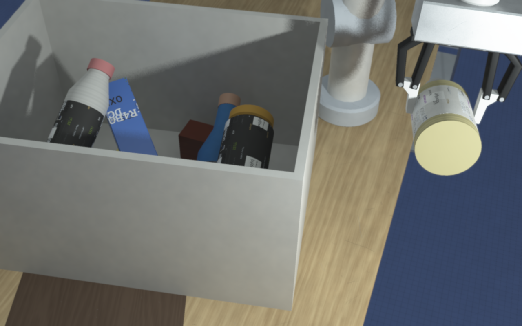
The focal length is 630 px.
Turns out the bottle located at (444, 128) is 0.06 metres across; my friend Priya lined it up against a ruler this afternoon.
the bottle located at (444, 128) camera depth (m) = 0.608
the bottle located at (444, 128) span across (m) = 0.06
